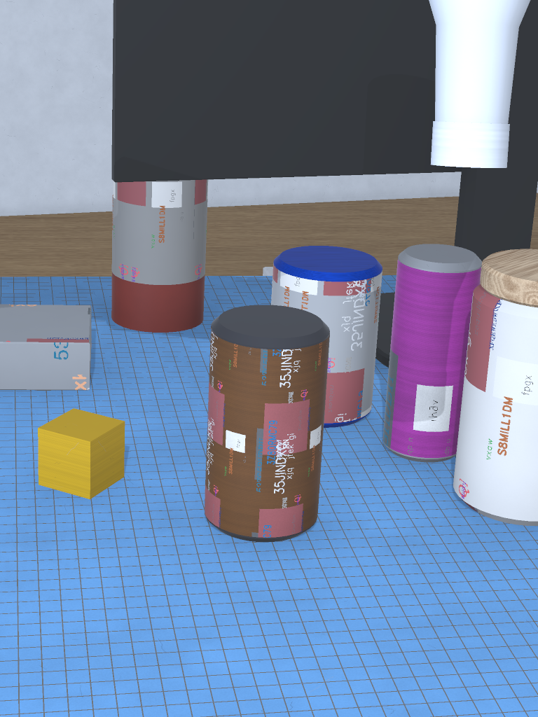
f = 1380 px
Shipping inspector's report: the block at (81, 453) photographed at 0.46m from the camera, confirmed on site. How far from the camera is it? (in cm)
46 cm
